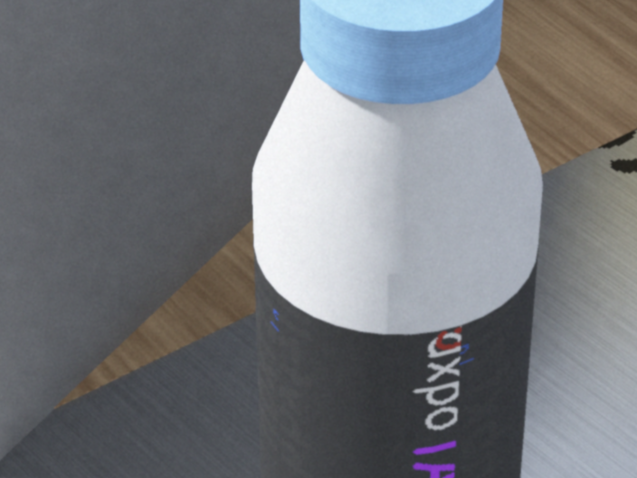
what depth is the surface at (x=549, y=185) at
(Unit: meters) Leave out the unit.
0.494

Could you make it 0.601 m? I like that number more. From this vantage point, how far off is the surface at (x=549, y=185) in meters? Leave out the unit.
0.494

